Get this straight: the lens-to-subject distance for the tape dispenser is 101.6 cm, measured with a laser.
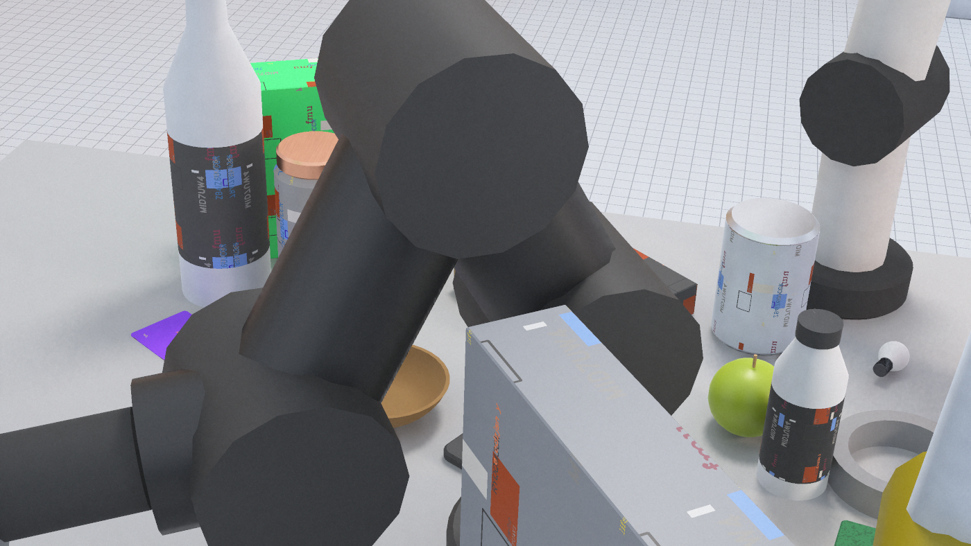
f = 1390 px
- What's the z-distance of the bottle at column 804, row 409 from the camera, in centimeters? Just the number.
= 93.1
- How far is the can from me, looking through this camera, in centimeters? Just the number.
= 108.2
